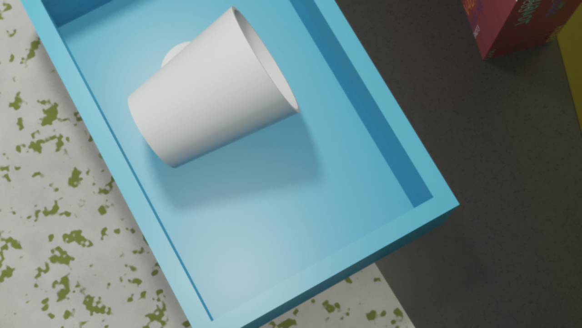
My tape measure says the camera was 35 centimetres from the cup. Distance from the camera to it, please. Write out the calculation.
Distance from the camera = 35.0 cm (your figure)
Answer: 35.0 cm
